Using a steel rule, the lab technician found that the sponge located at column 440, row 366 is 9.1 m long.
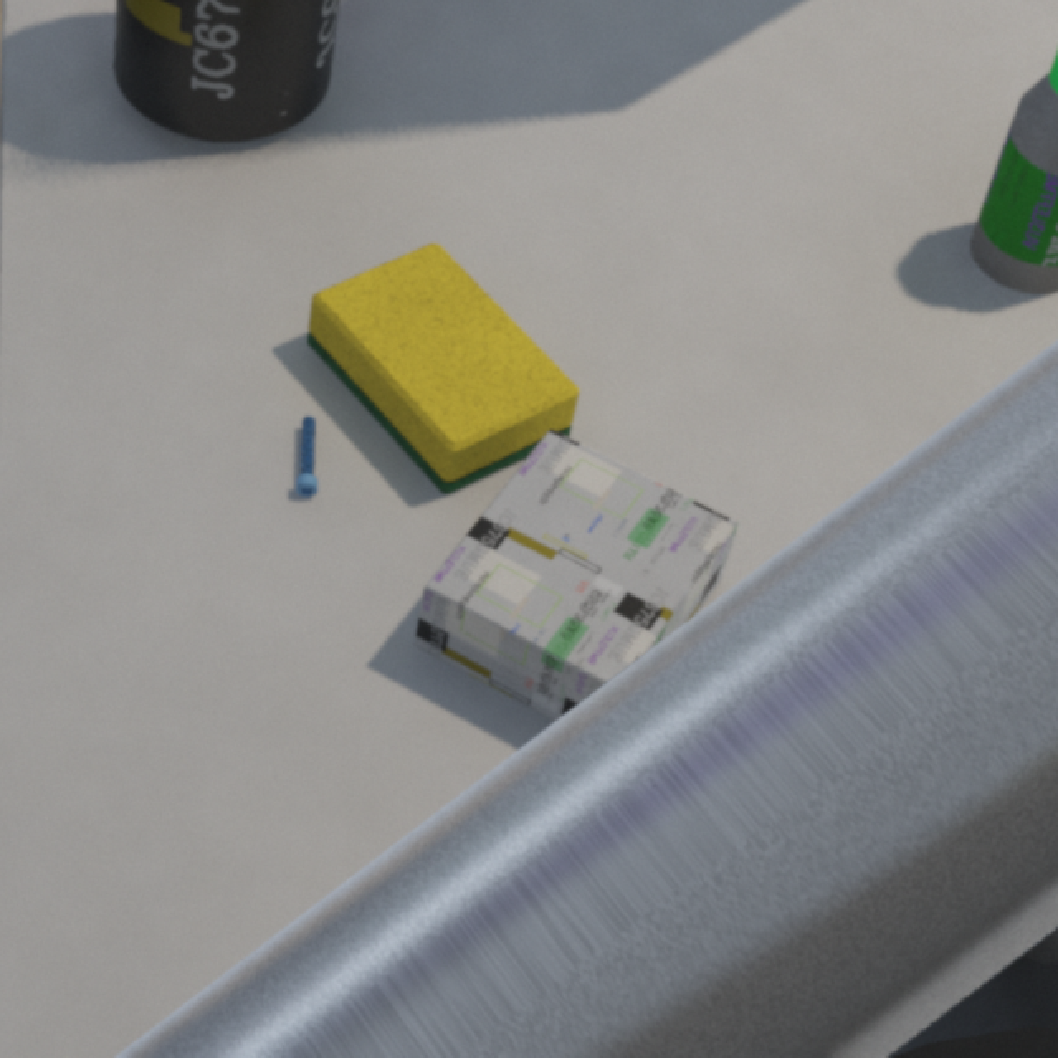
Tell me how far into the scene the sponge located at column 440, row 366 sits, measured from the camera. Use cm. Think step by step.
9.1 m can't be right, so I'll go by the picture.
Actual size ≈ 9.1 cm
Opposite edges: (360, 274), (525, 457)
Size in pixels = √((525 - 360)² + (457 - 274)²) = 246 px
Focal length ≈ 2810 px
Distance = focal length × actual size / size in pixels = 2810 × 9.1 / 246 = 103.9 cm
